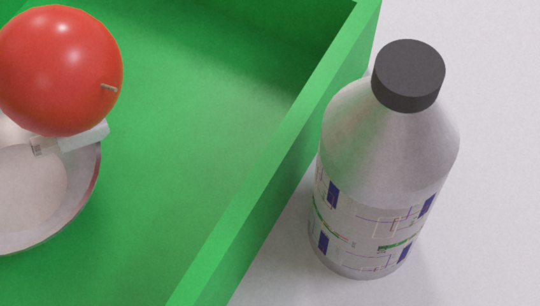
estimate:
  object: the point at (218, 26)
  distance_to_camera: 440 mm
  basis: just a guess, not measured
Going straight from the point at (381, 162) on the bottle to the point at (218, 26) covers 243 mm.
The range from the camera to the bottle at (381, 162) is 330 mm.
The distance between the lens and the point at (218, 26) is 533 mm.
